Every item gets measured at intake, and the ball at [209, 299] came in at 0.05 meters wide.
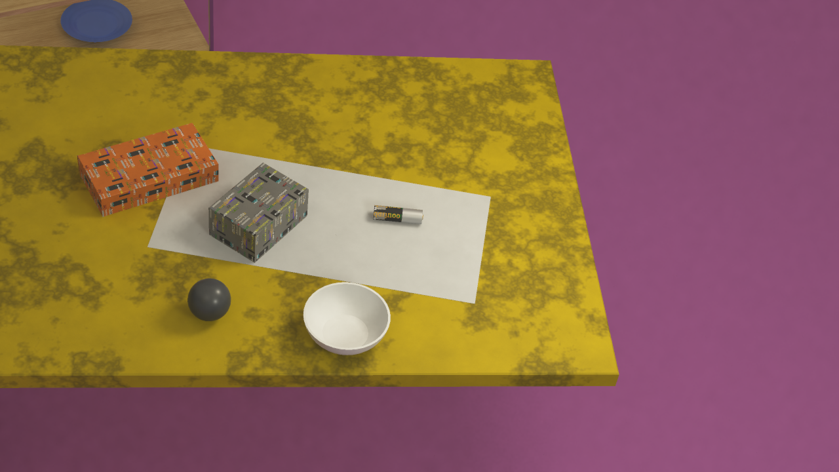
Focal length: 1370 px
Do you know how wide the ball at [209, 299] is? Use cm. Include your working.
Physical size = 5.0 cm (given)
No estimate is needed, so the answer is 5.0 cm.
